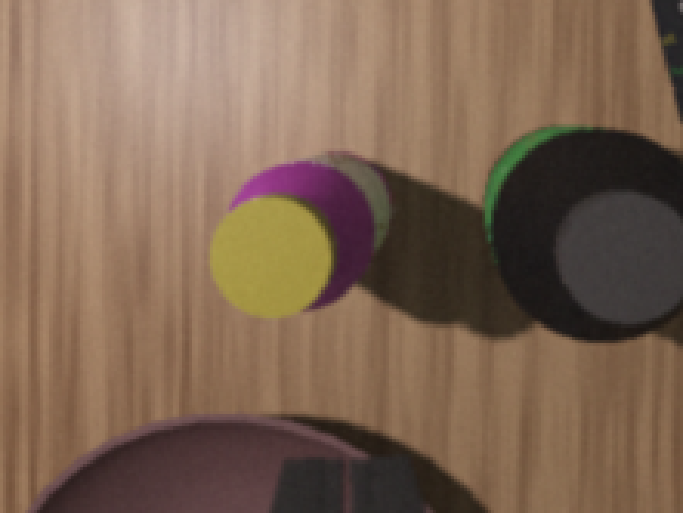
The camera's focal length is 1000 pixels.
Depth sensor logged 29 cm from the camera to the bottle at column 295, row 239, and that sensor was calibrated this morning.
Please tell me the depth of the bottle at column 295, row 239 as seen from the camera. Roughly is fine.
29 cm
